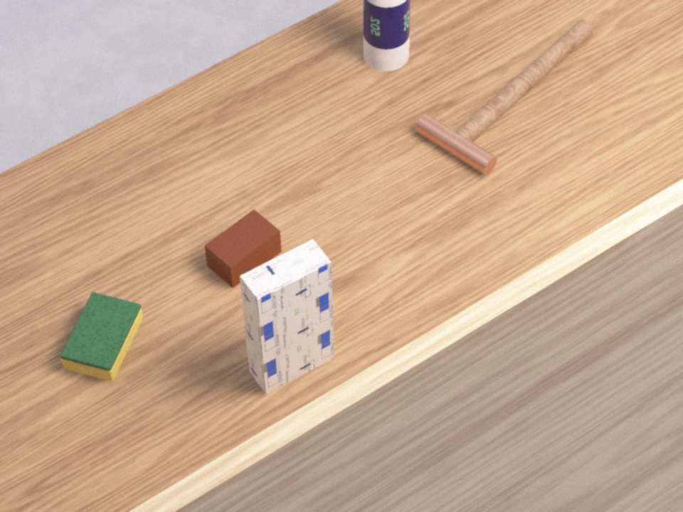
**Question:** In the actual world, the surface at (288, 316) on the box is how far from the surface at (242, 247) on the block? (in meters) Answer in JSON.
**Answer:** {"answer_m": 0.19}

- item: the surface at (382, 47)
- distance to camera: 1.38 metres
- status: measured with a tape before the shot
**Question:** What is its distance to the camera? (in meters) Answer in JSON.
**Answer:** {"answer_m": 1.38}

